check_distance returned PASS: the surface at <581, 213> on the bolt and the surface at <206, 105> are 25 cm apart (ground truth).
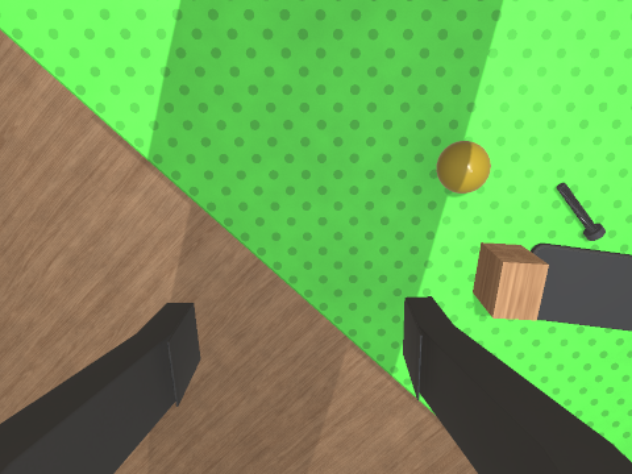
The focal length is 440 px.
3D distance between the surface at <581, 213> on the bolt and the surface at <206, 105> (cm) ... 25
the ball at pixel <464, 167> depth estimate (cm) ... 25.1
